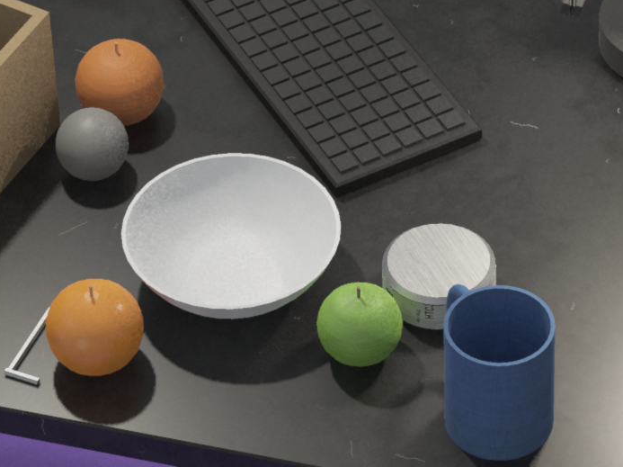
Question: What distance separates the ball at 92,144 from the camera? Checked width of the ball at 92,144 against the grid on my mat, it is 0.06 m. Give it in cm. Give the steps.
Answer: Real size ~ 6.0 cm (your figure)
Opposite edges: (56, 144), (128, 144)
Size in the image = 128 - 56 = 72 px
Focal length ~ 4120 px
Distance from the camera = focal length * real size / size in the image = 4120 * 6.0 / 72 = 343.3 cm
